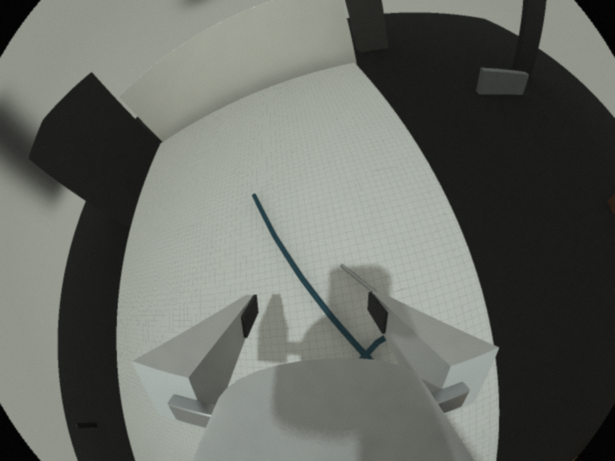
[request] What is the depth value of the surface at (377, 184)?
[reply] Approx. 24.7cm
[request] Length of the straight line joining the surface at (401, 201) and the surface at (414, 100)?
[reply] Approx. 145.5cm
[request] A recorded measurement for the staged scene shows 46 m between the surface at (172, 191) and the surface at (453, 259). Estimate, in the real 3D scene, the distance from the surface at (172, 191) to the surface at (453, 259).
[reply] It looks closer to 46.5cm, so I'd double-check that 46 m.
